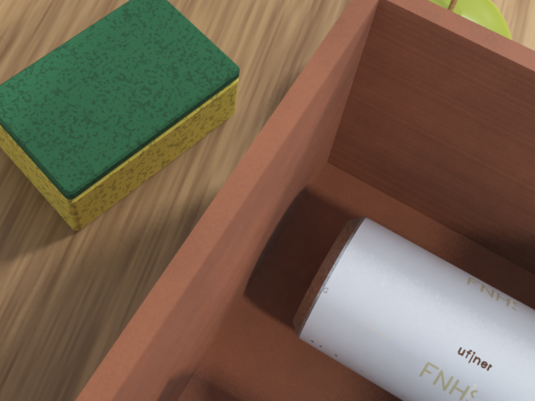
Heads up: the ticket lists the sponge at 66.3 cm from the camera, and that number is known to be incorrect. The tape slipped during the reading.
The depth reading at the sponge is 37.1 cm.
